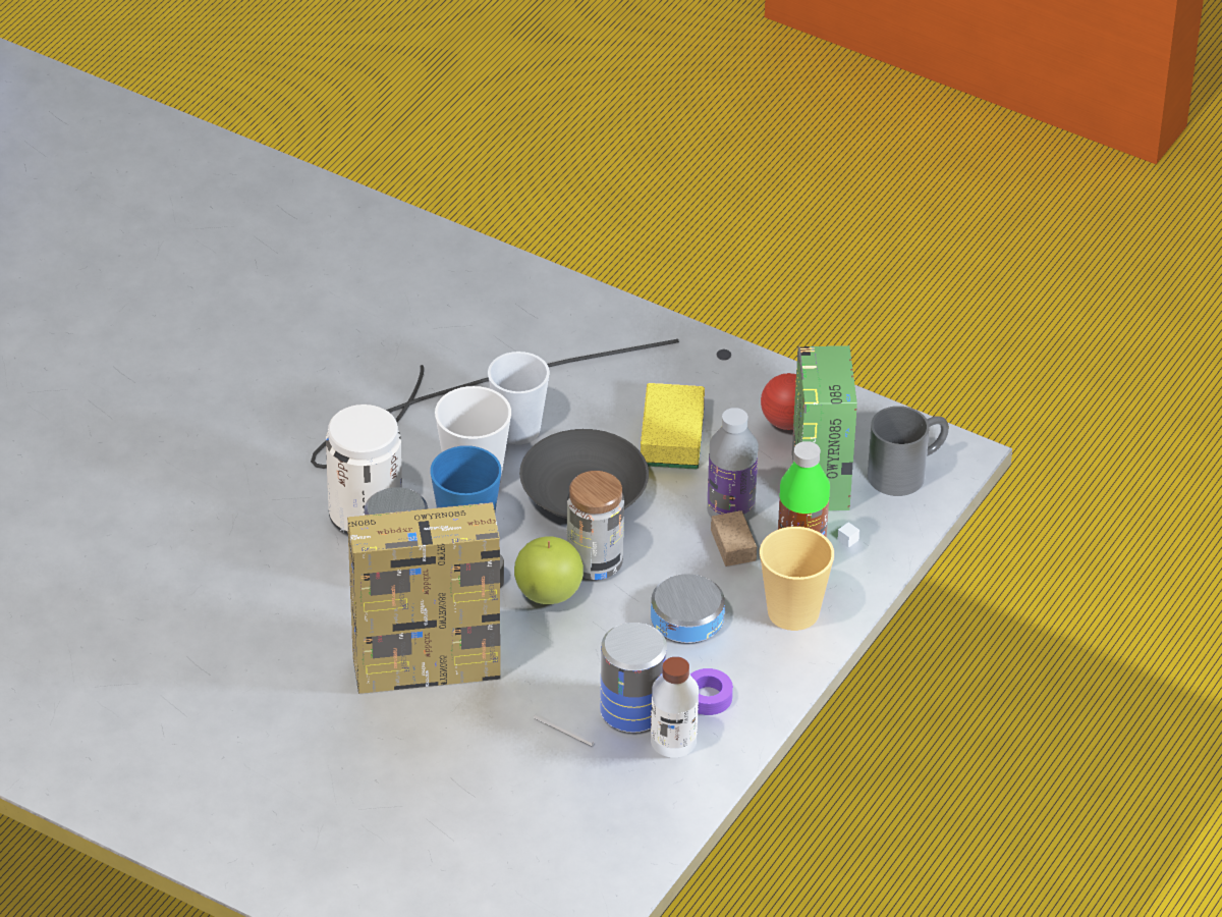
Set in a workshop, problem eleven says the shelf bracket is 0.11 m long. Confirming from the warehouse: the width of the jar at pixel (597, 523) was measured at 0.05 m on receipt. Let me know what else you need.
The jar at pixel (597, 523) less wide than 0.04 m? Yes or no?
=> no
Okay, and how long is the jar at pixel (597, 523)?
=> 0.1 m
